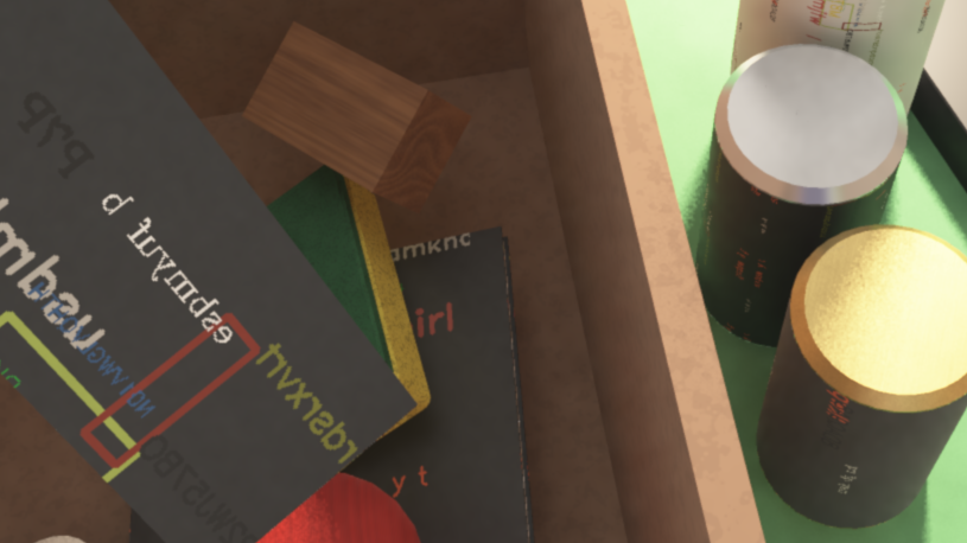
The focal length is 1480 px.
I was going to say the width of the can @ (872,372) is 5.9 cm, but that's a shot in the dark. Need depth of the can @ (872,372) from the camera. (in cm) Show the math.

Actual size ≈ 6.4 cm
Opposite edges: (782, 327), (956, 425)
Apparent size = √((956 - 782)² + (425 - 327)²) = 200 px
Depth = focal length · actual size / apparent size = 1480 · 6.4 / 200 = 47.4 cm
